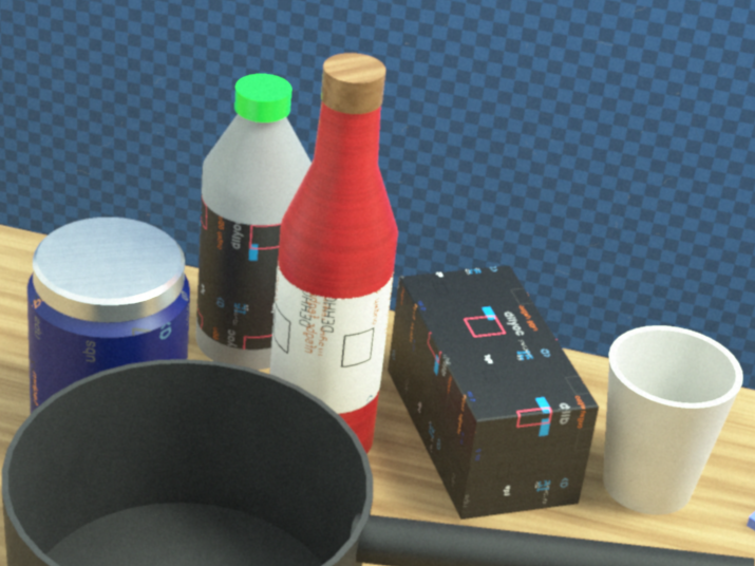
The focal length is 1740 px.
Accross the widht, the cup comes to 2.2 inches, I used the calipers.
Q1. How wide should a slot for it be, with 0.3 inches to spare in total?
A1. That comes to 2.5 inches.

